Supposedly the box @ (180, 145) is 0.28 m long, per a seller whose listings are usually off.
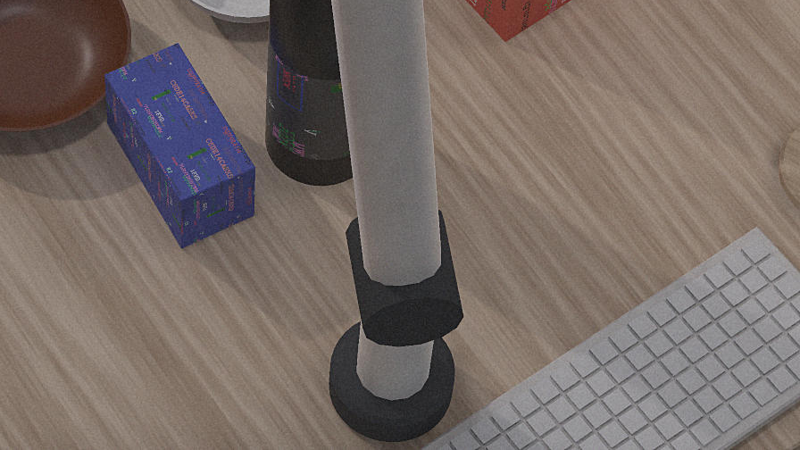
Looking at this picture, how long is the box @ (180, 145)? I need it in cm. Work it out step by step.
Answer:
Depth ≈ 217.8 cm
Edges: (132, 62), (228, 226)
Apparent size = √((228 − 132)² + (226 − 62)²) = 190 px
Focal length ≈ 2800 px
Physical size = depth × apparent size / focal length = 217.8 × 190 / 2800 = 14.8 cm
